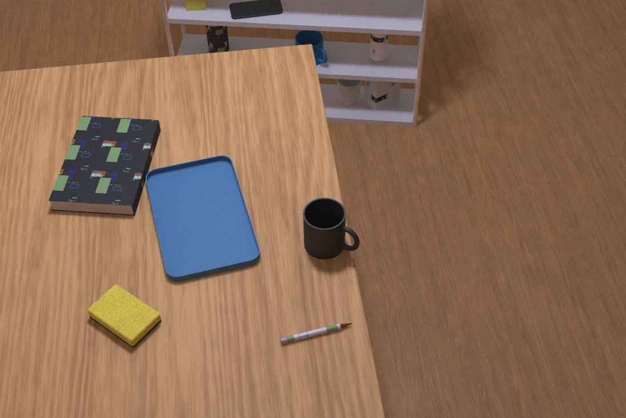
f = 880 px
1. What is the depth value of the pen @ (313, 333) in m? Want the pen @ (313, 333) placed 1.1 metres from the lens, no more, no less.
1.55 metres
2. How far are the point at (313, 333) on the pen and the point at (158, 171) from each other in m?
0.51 metres
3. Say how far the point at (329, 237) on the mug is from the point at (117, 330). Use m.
0.41 metres
